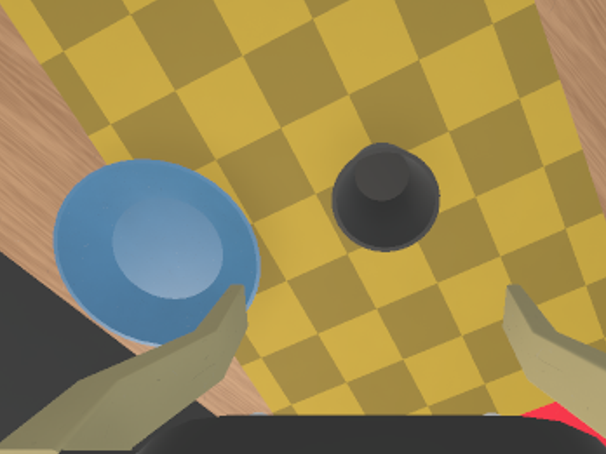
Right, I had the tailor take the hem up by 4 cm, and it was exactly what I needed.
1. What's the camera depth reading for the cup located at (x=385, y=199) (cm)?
Close to 37.9 cm.
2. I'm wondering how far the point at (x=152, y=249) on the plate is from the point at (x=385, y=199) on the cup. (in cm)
roughly 18.7 cm
